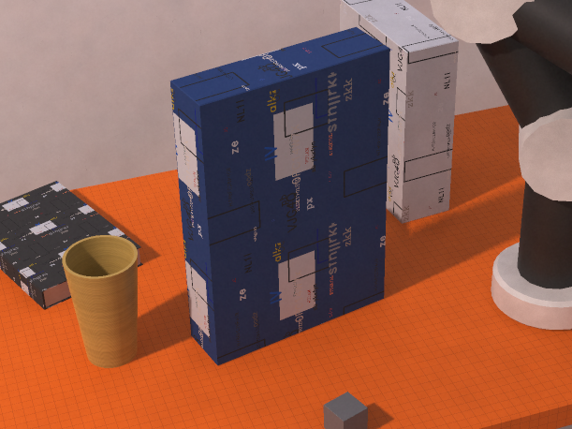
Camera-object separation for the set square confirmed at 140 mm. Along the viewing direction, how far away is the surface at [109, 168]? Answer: 1624 mm
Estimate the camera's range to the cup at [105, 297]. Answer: 1130 mm
